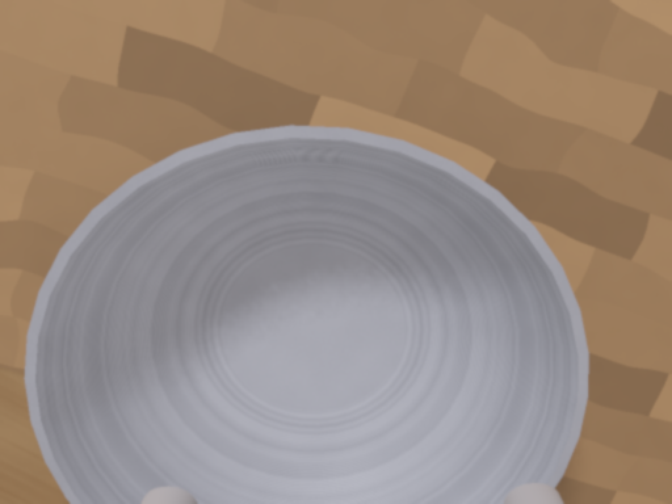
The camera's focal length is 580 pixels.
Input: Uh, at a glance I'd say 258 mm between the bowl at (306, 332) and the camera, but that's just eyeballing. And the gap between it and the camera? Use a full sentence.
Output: Seen from the camera, the bowl at (306, 332) lies at a depth of 216 mm.
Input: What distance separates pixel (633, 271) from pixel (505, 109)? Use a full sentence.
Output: The vector from pixel (633, 271) to pixel (505, 109) has a length of 78 mm.
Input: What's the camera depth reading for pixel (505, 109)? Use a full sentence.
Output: Along the camera's viewing axis, pixel (505, 109) is 195 mm out.
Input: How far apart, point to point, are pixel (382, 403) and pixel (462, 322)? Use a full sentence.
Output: As the crow flies, pixel (382, 403) to pixel (462, 322) is 47 mm.
